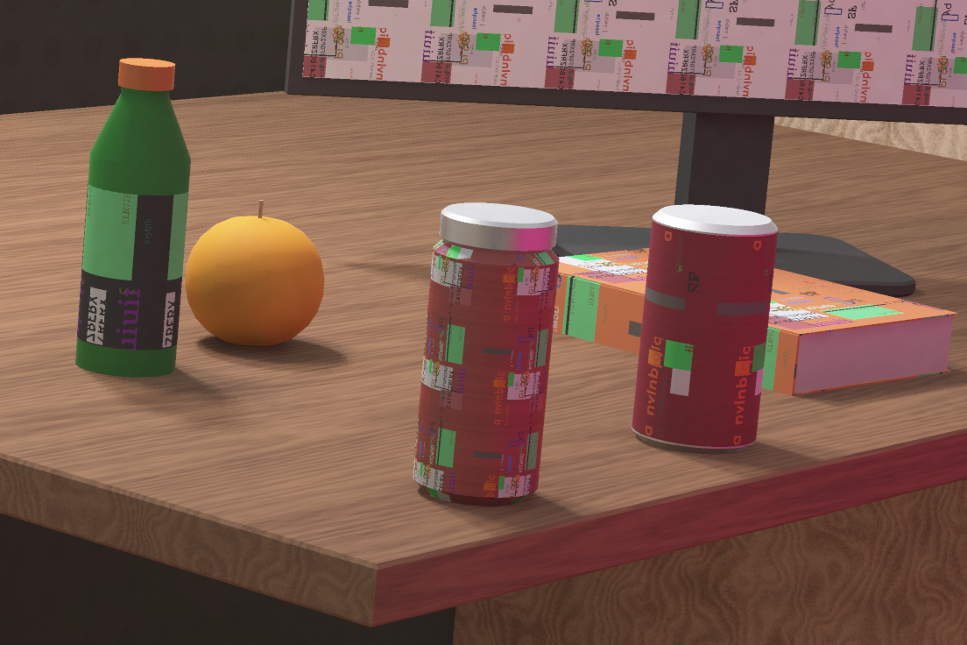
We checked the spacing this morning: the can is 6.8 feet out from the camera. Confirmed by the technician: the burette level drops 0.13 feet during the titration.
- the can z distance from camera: 6.8 feet
